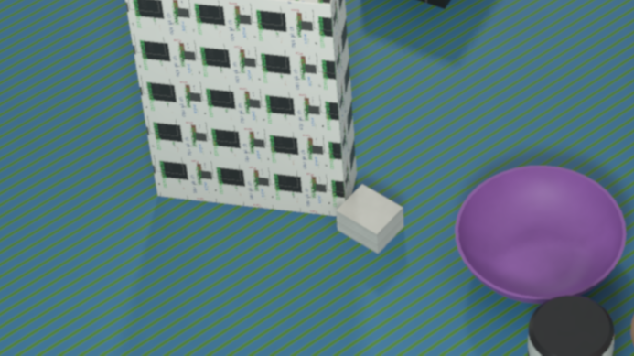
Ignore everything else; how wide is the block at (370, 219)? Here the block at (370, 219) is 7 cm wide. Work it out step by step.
Actual size = 7.0 cm, as given
There's nothing to calculate: the width is 7.0 cm.
